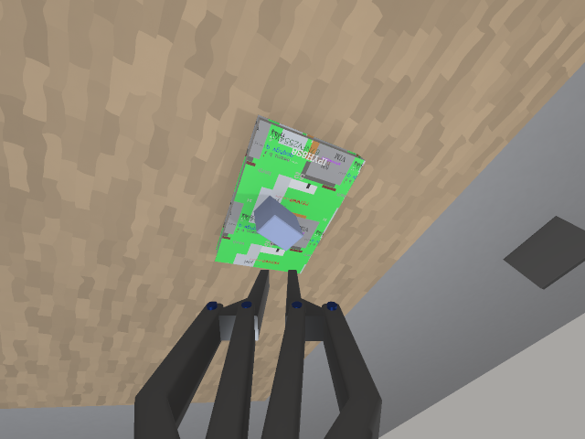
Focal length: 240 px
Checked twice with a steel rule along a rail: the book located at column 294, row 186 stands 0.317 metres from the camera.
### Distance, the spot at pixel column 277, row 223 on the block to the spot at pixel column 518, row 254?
2.258 metres.

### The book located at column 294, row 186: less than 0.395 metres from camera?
Yes.

